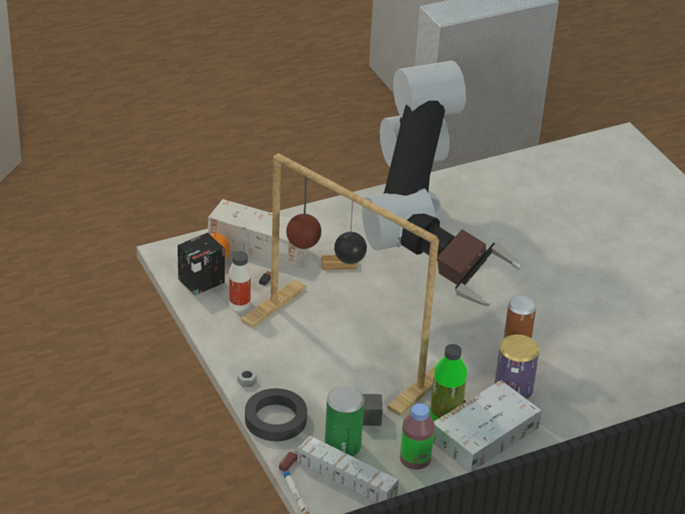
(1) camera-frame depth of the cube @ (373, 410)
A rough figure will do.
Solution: ~10ft
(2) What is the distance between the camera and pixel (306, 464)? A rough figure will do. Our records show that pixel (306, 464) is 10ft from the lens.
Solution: 10ft
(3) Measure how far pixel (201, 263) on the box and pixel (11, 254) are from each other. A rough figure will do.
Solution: ~5ft
